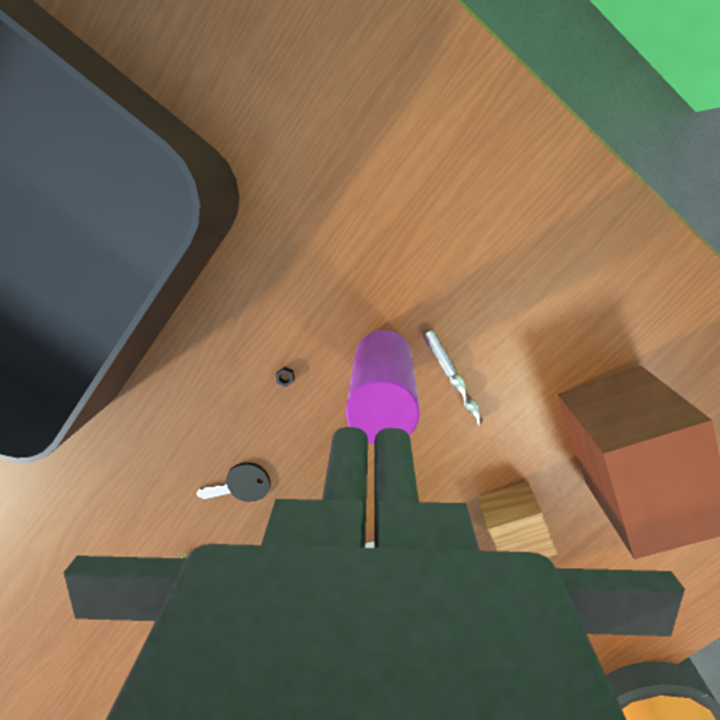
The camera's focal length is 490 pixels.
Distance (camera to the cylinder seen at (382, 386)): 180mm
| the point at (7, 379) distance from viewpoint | 246mm |
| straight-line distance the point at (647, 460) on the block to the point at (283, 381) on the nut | 164mm |
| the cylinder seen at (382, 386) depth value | 180mm |
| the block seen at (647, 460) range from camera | 193mm |
